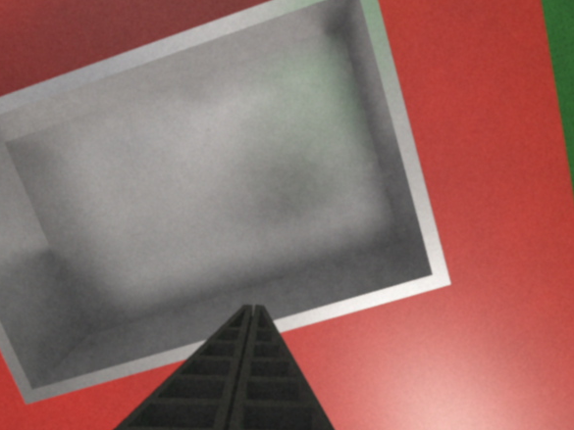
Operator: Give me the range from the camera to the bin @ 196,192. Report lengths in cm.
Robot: About 28.5 centimetres
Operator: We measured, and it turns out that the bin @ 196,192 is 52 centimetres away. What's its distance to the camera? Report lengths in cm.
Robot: 52 centimetres
